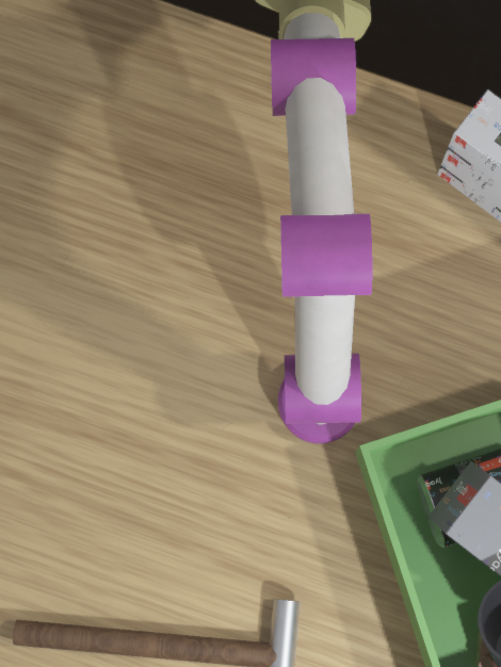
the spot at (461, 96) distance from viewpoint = 2.09 m
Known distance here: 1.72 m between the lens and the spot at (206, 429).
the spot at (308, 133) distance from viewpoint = 1.35 m
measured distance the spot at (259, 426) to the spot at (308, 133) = 0.45 m
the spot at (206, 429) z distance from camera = 1.72 m
